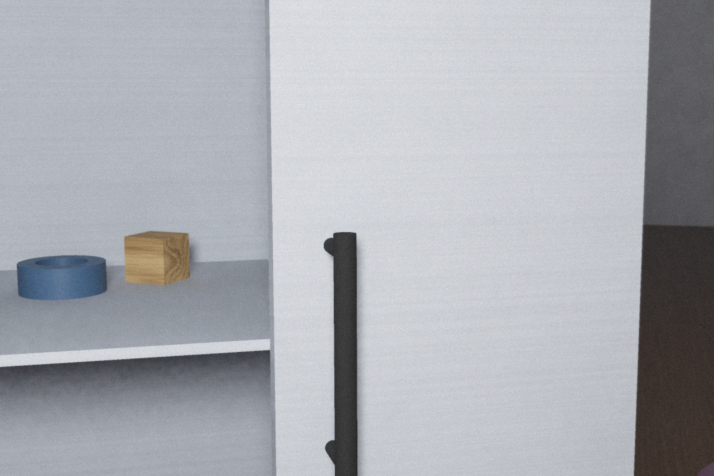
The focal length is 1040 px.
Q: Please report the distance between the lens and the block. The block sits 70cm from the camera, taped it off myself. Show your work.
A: Depth = 70.0 cm, as given
There's nothing to calculate: the depth is 70.0 cm.
